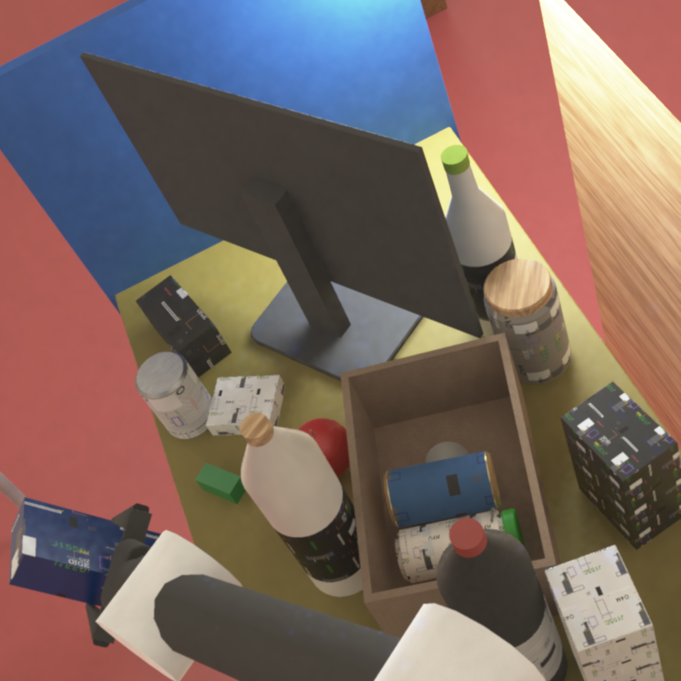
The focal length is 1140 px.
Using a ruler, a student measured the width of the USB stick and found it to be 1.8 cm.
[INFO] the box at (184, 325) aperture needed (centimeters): 6.5
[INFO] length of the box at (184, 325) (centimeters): 14.6
